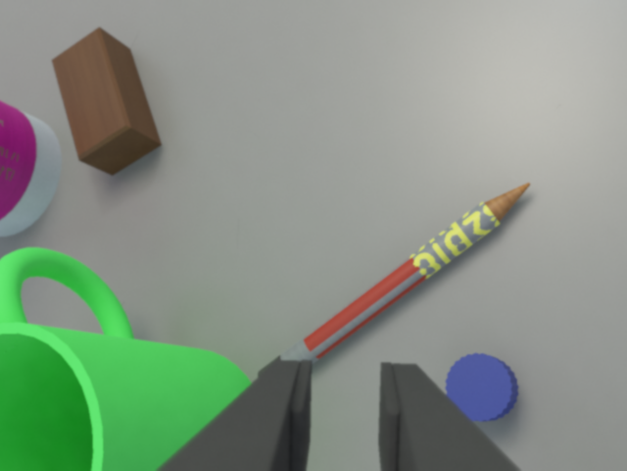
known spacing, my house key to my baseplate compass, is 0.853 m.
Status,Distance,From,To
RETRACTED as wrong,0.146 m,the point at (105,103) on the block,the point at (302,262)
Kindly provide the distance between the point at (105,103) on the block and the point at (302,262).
0.107 m
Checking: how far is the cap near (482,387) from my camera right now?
0.217 m
